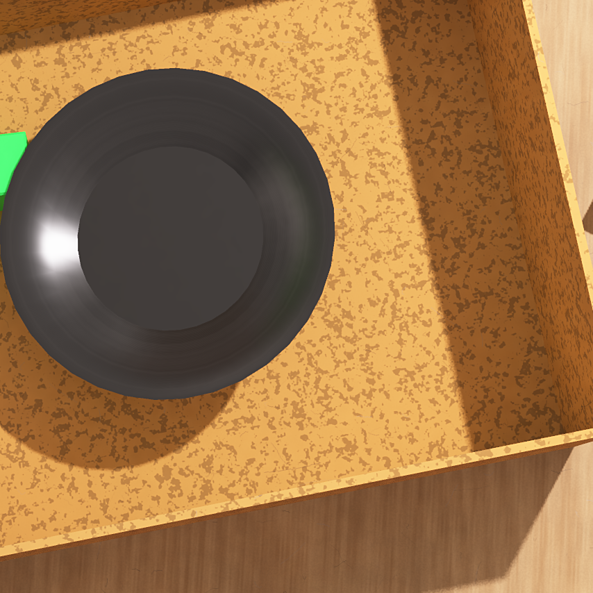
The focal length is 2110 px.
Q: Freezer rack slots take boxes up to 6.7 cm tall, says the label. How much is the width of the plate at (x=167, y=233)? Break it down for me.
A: Depth ≈ 98.3 cm
Opposite edges: (42, 346), (292, 120)
Size in the image = sqrt((292 - 42)^2 + (346 - 120)^2) = 337 px
Physical size = depth * size in the image / focal length = 98.3 * 337 / 2110 = 15.7 cm
